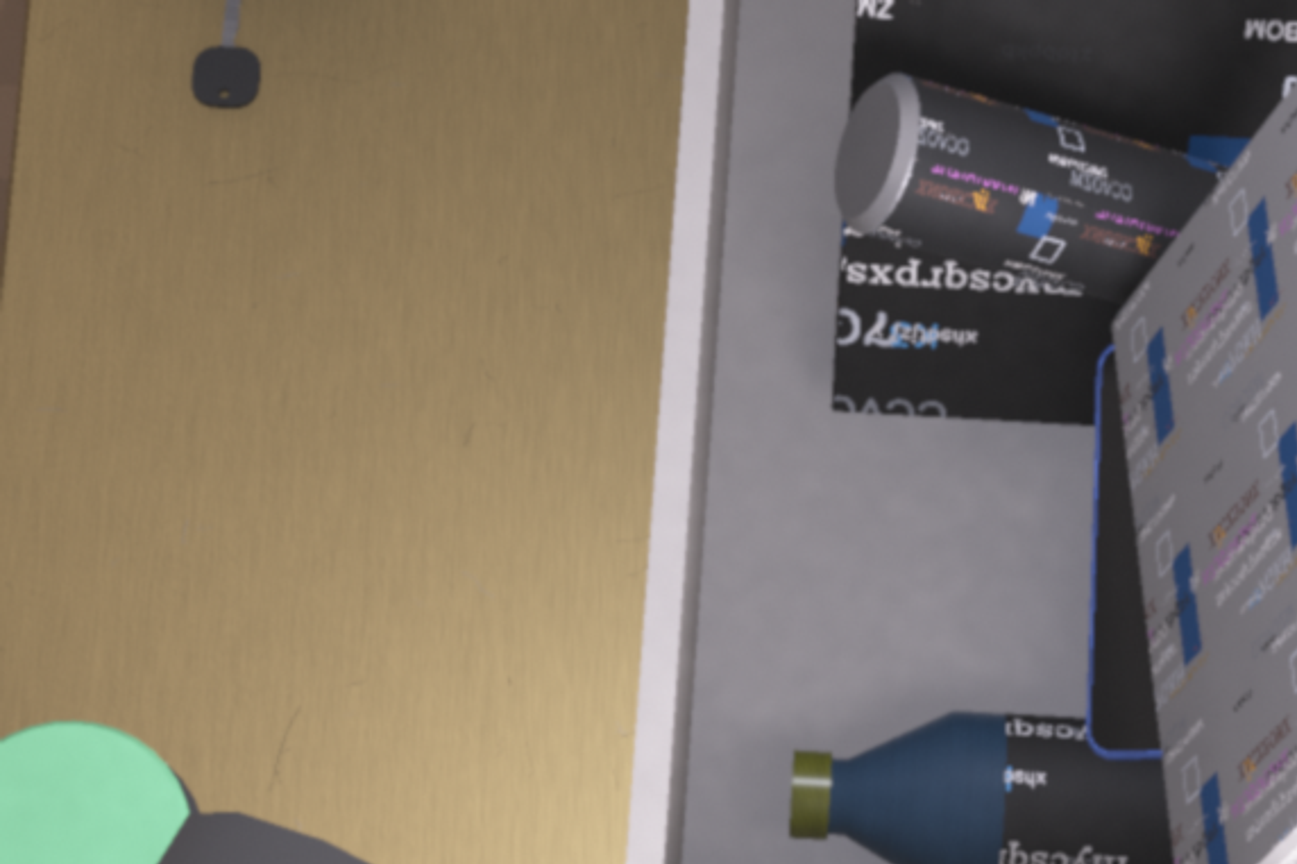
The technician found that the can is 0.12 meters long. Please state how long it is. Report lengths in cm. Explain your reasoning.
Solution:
Real size = 12.0 cm (given)
So the length is 12.0 cm.
